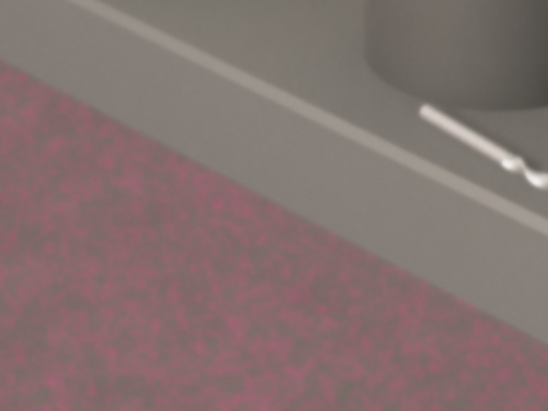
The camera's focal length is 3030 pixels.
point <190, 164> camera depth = 98.8 inches
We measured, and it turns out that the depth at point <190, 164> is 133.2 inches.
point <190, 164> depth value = 133.2 inches
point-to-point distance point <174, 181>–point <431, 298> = 14.6 inches
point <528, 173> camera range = 32.8 inches
